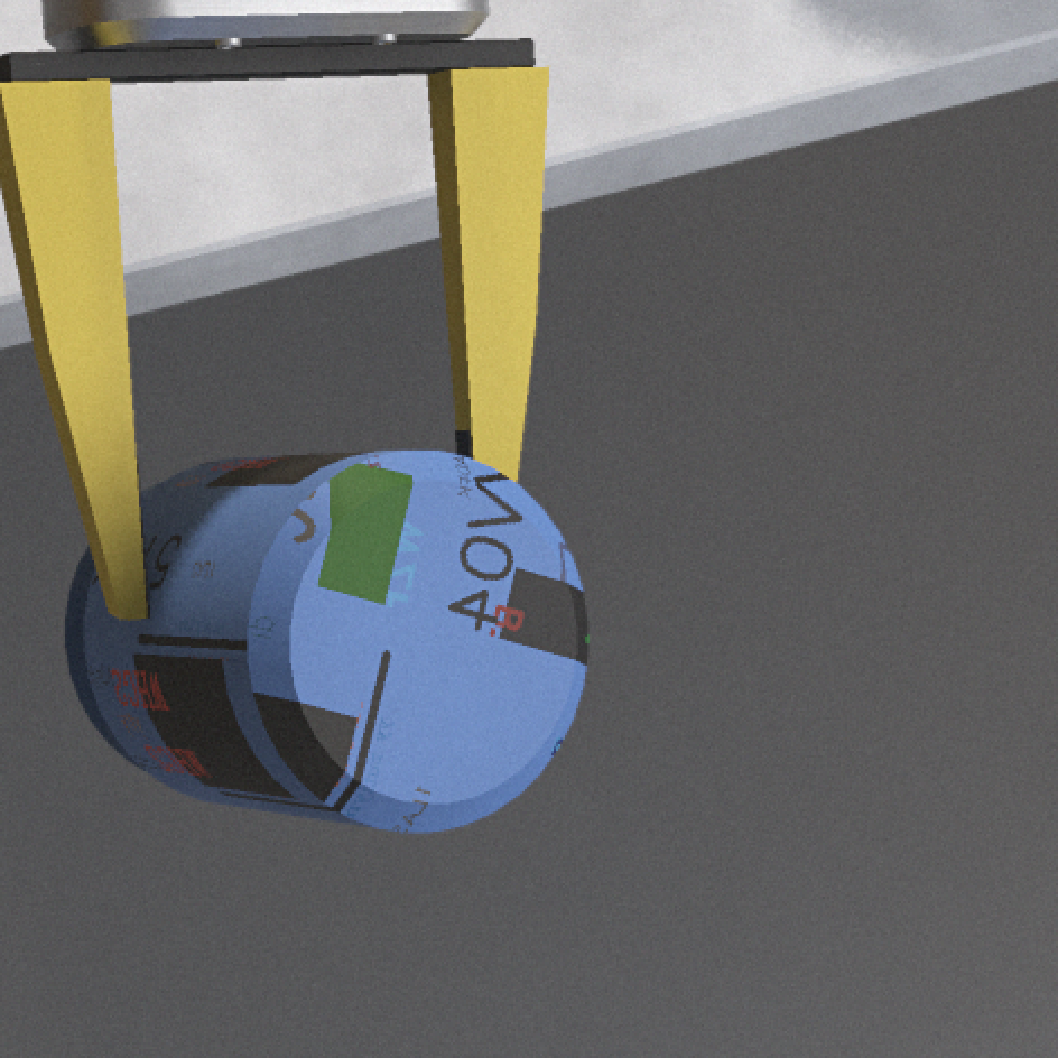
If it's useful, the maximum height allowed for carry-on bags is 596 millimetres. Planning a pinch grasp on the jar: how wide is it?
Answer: The jar measures 71 millimetres across.
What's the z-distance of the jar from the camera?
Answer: The range from the camera to the jar is 714 millimetres.
